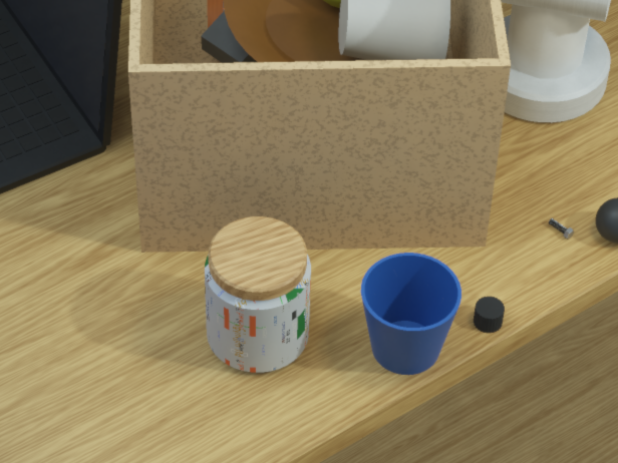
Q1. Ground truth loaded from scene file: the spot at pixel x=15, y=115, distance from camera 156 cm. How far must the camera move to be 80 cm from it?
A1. That would be 76 cm.

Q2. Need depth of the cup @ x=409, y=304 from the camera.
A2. The depth is 143 cm.

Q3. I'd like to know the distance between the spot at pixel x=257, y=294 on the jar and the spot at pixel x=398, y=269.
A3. Straight line: 12 cm.

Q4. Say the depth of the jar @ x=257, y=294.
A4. 134 cm.

